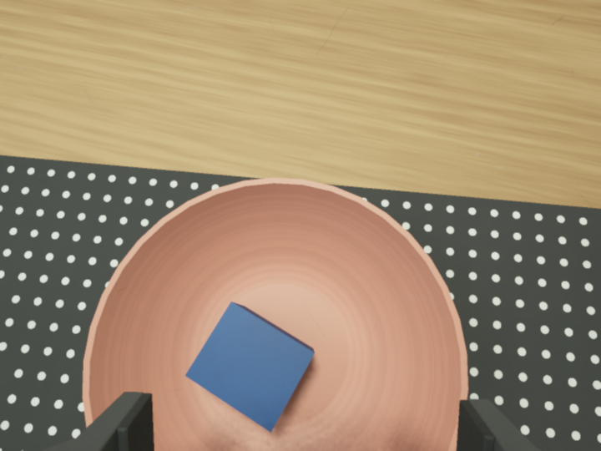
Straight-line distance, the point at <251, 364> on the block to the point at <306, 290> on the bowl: 6.2 centimeters.
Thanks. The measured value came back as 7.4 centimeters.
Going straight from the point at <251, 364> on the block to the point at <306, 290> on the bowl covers 7.4 centimeters.
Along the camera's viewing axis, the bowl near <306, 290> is 27.2 centimeters out.
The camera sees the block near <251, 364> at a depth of 21.3 centimeters.
